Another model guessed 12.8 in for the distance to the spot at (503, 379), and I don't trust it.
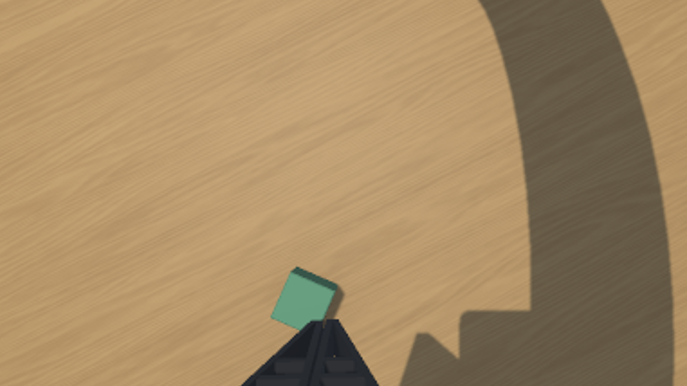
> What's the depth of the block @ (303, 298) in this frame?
15.8 in
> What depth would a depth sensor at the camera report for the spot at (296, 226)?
17.2 in
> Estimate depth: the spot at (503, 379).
16.7 in
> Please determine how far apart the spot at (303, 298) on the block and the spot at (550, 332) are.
7.2 in
